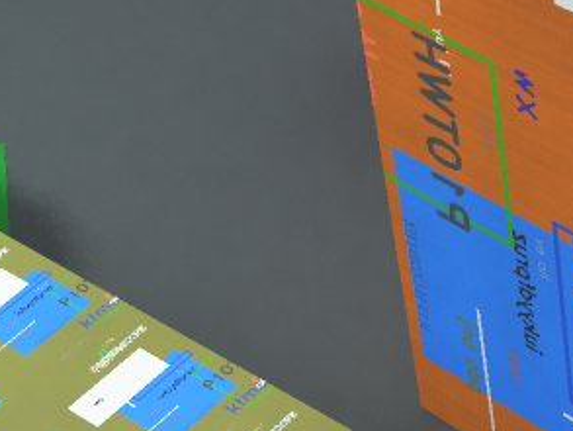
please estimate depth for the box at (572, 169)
20.8 in
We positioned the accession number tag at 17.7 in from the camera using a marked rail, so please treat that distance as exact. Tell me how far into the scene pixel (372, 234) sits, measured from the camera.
27.5 in
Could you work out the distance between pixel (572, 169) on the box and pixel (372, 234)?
6.9 in
